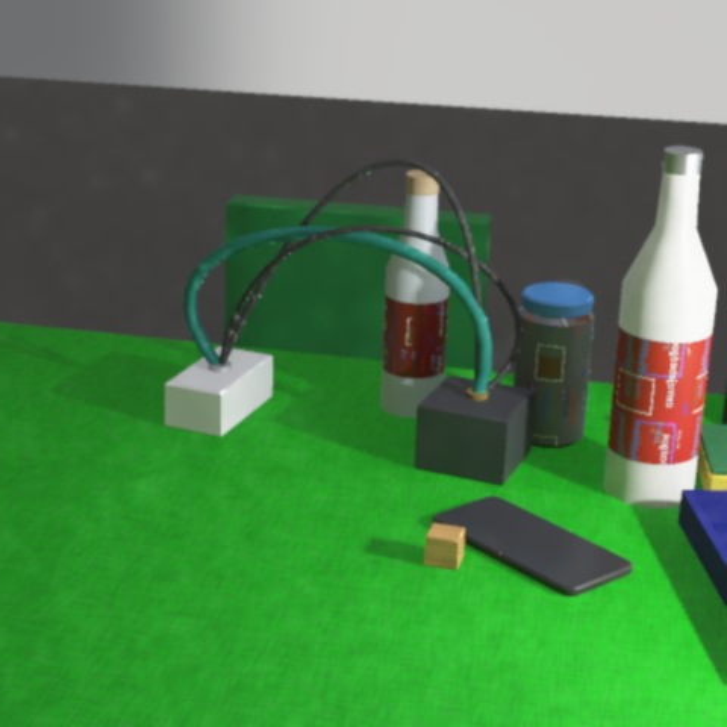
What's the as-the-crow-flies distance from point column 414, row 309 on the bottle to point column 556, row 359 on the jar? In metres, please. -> ~0.14 metres
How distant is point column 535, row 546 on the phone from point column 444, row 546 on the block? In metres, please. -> ~0.08 metres
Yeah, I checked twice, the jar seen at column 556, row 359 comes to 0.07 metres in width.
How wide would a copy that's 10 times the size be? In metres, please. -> 0.7 metres
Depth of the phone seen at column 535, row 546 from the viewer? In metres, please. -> ~1.43 metres
